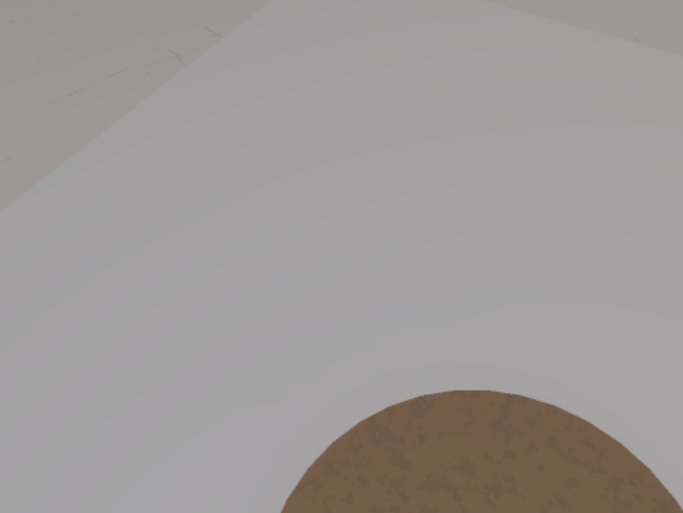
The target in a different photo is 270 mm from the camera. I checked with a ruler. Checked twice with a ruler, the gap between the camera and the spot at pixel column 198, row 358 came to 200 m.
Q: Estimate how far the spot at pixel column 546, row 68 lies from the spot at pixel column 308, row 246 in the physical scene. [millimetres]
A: ~123 mm.
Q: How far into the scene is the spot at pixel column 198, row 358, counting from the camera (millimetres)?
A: About 200 mm, going by the photo. Is 200 m a typo?
